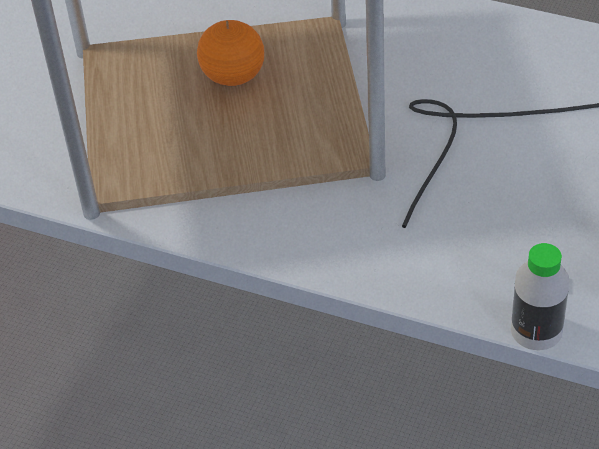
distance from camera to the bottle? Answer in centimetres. 124cm
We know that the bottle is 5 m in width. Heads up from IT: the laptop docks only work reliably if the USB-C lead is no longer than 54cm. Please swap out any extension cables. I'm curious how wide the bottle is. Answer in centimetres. 5 m can't be right. It looks like about 5cm.
